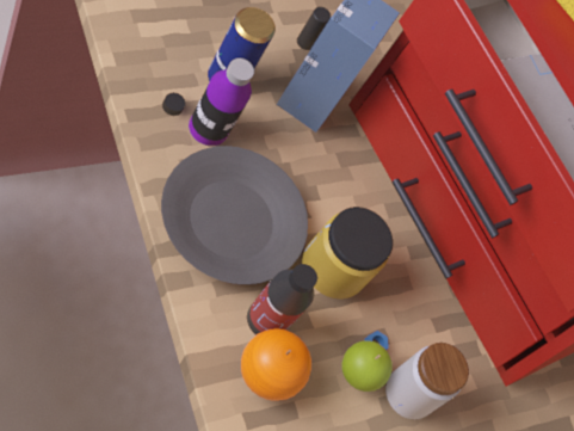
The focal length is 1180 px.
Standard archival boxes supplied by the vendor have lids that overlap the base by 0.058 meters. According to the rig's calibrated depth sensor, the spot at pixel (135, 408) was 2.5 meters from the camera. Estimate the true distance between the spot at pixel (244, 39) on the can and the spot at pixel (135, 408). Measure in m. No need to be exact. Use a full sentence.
Between the spot at pixel (244, 39) on the can and the spot at pixel (135, 408), the distance is 1.1 meters.
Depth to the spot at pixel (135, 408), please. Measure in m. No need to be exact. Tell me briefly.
The depth of the spot at pixel (135, 408) is 2.5 meters.
